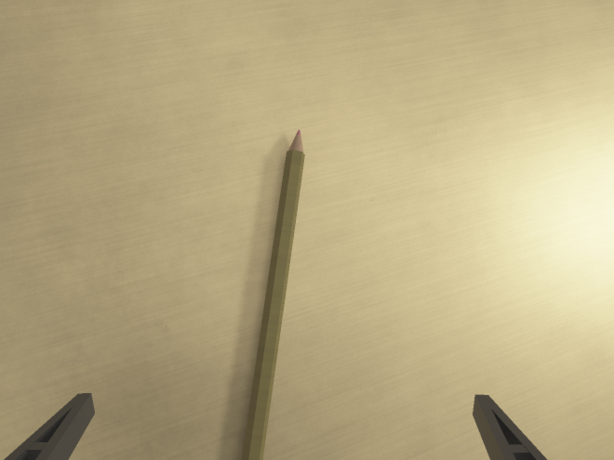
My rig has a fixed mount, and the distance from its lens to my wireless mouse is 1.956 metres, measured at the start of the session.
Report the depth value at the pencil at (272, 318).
0.187 metres
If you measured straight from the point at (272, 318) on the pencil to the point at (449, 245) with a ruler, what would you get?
0.082 metres
